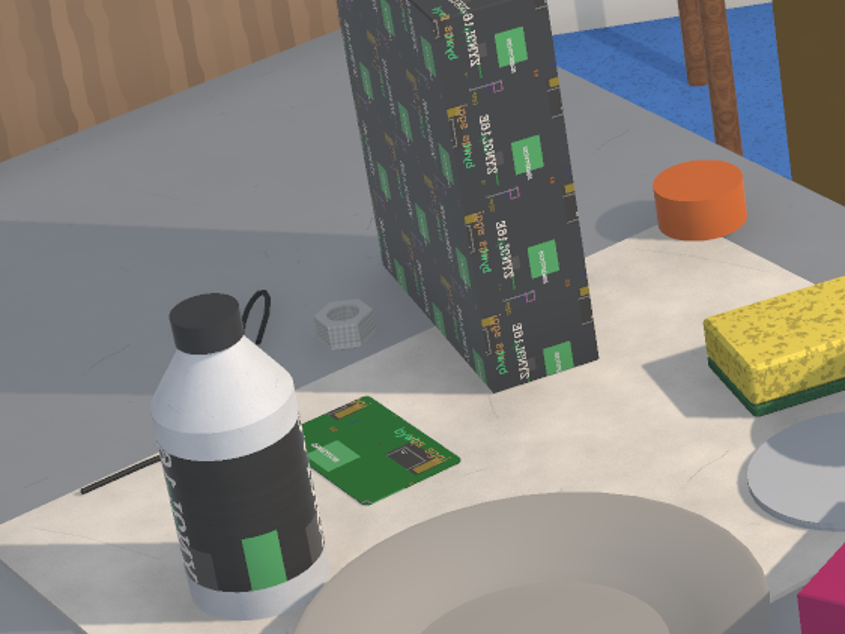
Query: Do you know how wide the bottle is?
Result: Something like 0.06 meters.
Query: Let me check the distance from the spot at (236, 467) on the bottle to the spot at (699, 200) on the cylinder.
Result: Around 0.37 meters, point to point.
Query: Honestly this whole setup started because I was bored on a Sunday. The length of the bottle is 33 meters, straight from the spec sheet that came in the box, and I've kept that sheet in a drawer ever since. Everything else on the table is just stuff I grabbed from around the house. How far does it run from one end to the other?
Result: Roughly 0.15 meters. The 33 meters figure must have the wrong number or unit.
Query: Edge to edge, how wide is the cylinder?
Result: I'd say 0.04 meters.
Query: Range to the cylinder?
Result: Depth: 1.71 meters.
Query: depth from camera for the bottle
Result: The camera is 1.43 meters from the bottle.
